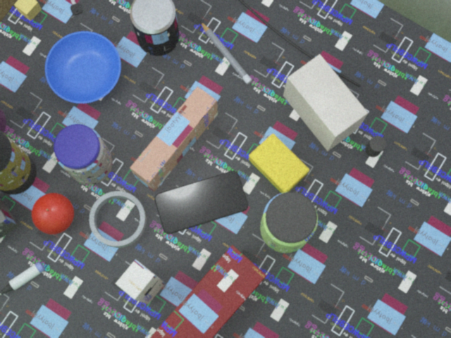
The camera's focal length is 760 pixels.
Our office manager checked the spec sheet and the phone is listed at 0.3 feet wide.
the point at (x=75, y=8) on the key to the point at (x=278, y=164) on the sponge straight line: 2 feet.
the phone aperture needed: 0.3 feet.
